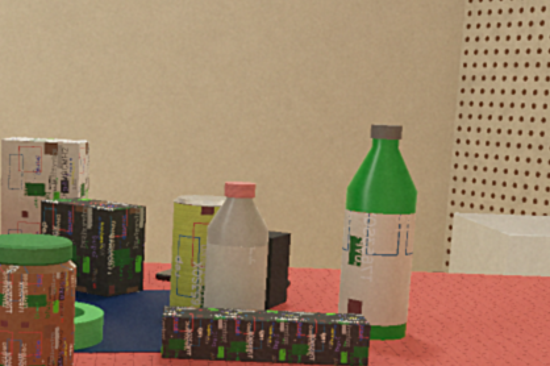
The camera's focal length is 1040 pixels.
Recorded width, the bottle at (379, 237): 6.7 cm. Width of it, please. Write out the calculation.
Real size = 6.7 cm (given)
Answer: 6.7 cm
